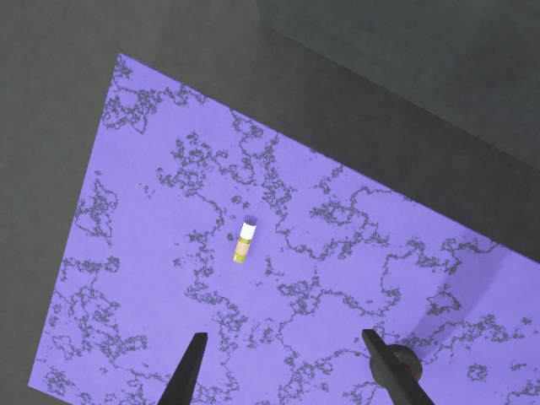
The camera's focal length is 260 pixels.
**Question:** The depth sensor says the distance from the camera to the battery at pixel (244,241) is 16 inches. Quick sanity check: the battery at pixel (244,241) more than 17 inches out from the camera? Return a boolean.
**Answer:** False

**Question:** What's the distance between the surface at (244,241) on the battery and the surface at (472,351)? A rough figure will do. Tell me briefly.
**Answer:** Straight line: 17 inches.

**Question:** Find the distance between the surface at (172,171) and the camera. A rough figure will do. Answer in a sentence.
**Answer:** It's 16 inches away.

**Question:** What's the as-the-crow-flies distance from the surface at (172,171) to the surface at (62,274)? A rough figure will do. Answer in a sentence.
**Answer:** I get 11 inches.

